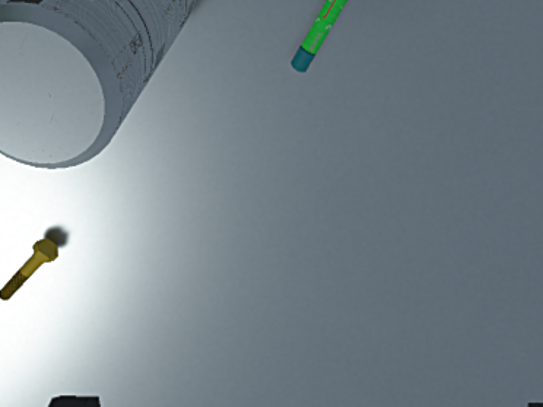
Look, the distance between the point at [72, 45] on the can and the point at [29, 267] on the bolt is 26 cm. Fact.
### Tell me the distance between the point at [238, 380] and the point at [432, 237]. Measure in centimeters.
approximately 17.4 cm

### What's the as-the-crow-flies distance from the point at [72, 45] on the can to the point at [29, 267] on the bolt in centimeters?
26 cm

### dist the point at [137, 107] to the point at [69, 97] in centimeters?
approximately 17 cm

